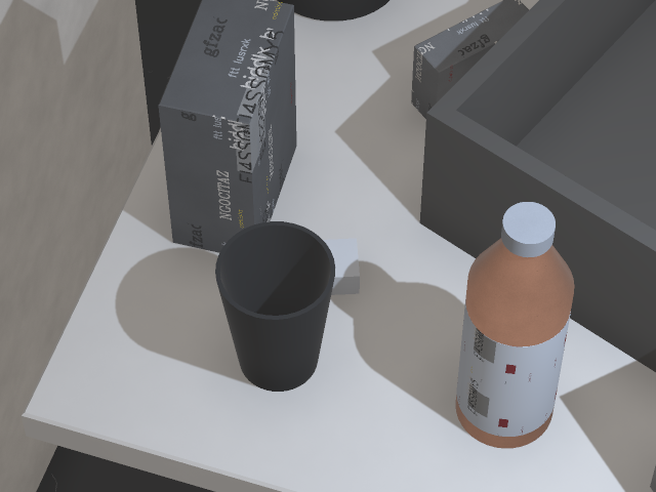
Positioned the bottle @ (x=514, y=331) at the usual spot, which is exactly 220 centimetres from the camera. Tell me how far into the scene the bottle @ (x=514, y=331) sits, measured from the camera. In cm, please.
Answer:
220 cm
